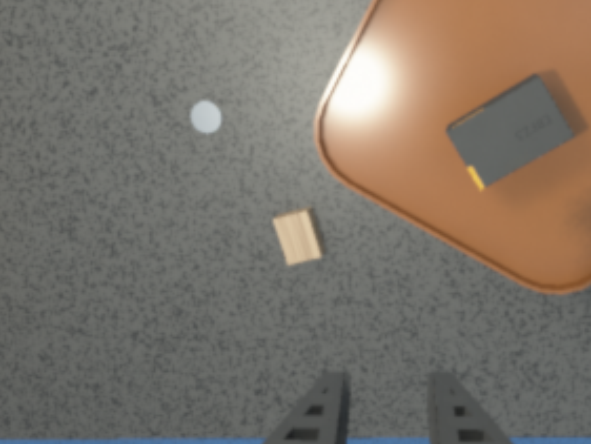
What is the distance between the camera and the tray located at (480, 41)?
38.3cm

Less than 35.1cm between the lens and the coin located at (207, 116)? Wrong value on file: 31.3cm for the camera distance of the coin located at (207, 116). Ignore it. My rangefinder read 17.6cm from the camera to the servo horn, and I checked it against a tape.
no

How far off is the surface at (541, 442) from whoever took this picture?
136.8cm

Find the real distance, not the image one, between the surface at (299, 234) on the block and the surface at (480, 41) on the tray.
17.7cm

